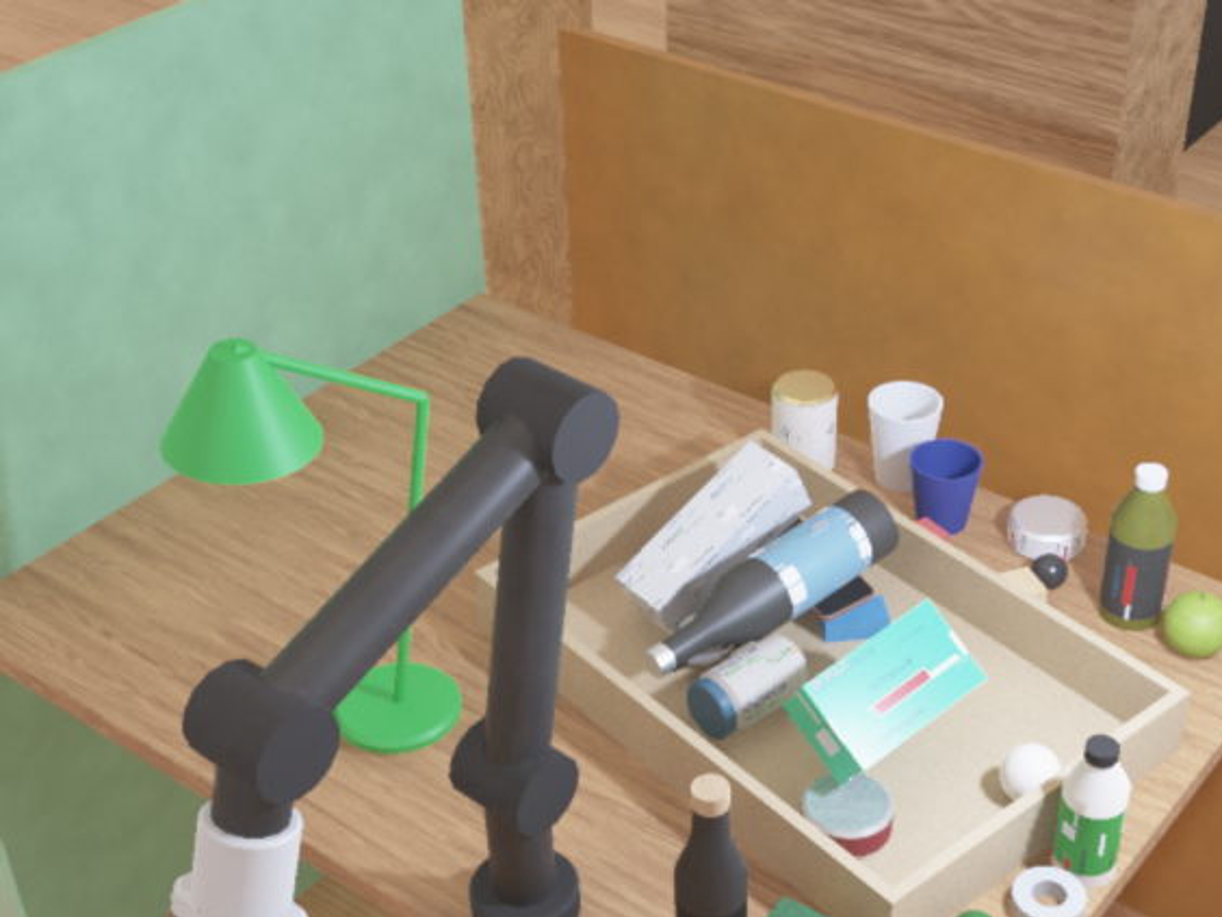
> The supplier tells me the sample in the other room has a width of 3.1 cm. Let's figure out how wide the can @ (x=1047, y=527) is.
About 8 cm.
